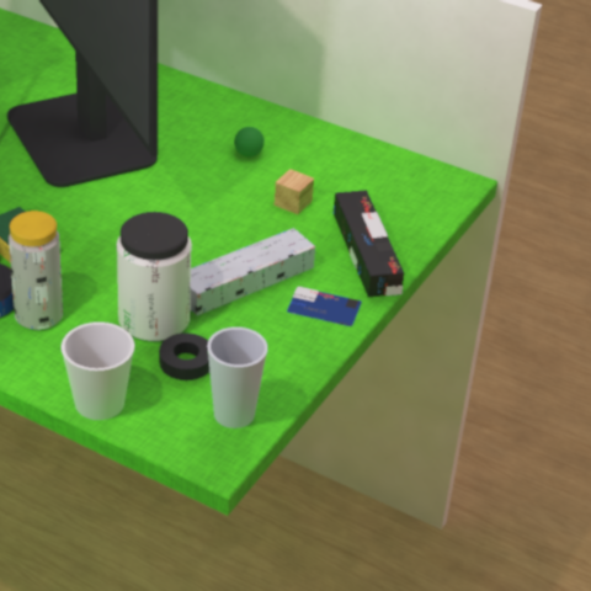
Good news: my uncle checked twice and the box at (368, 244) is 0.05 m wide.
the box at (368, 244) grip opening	0.05 m.
